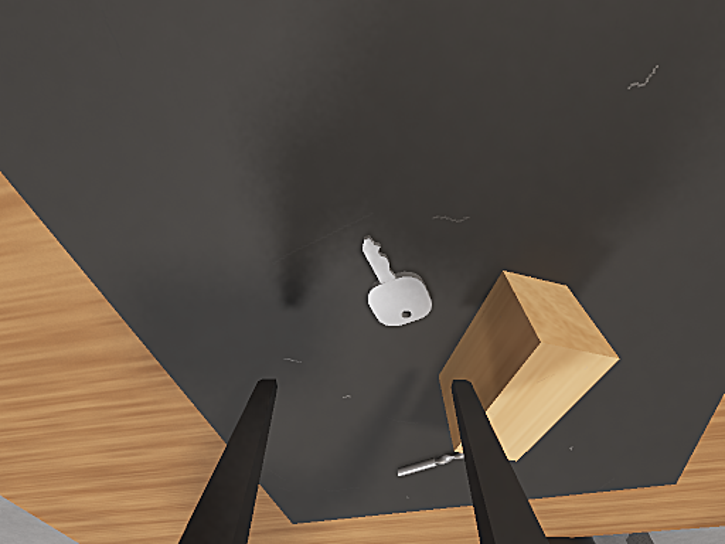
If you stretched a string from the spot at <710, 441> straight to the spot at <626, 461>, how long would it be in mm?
44 mm

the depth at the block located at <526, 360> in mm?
114 mm

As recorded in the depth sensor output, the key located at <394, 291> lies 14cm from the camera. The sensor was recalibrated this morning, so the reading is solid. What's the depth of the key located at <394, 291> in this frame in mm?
140 mm

